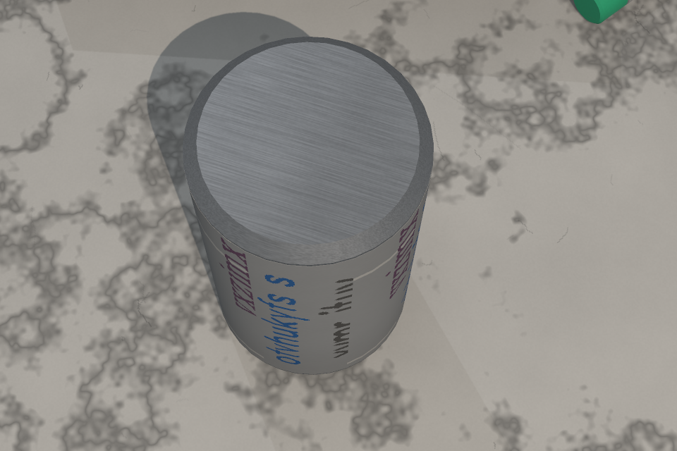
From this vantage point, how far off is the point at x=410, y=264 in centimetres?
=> 36.3 cm
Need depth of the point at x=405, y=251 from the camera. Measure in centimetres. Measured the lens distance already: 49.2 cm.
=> 49.2 cm
